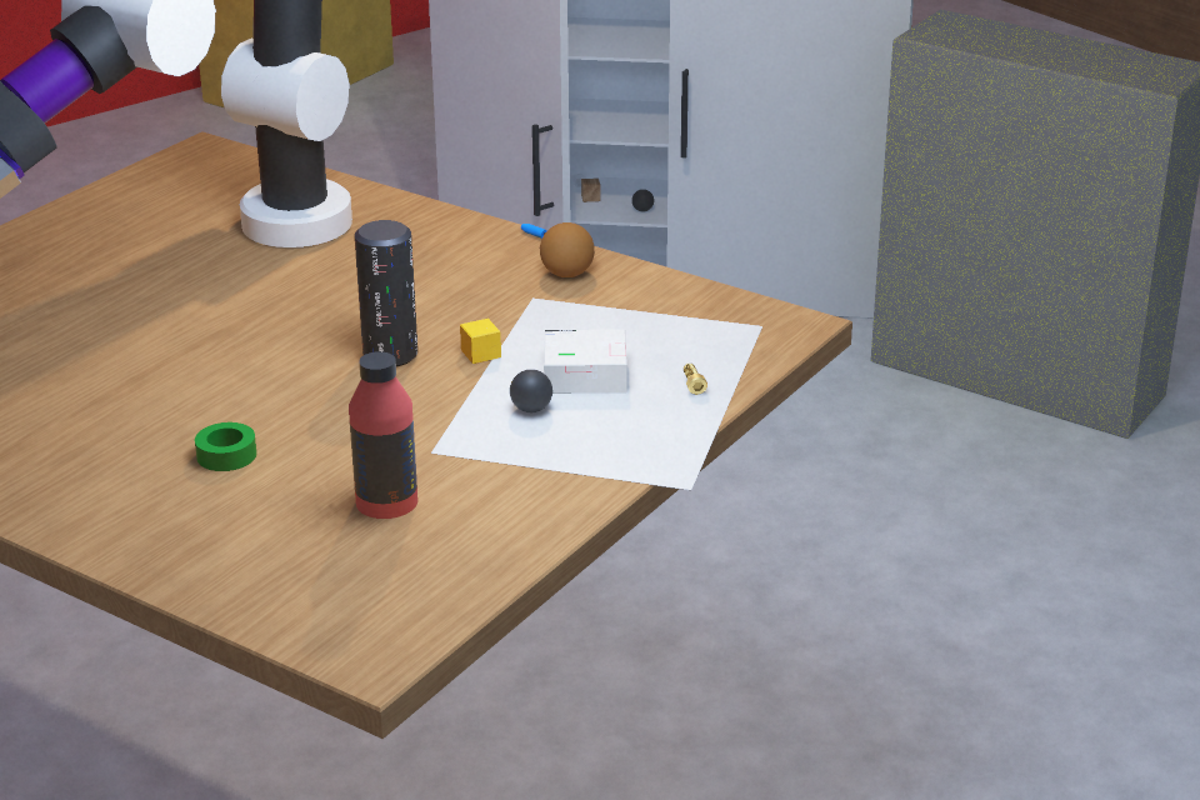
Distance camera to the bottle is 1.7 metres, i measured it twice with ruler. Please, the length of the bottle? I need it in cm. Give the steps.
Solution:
Distance ≈ 170.0 cm (your figure)
Edge pixels: (376, 353), (388, 517)
Span in the image = sqrt((388 - 376)^2 + (517 - 353)^2) = 164 px
Focal length ≈ 2050 px
True span = distance * span in the image / focal length = 170.0 * 164 / 2050 = 13.6 cm
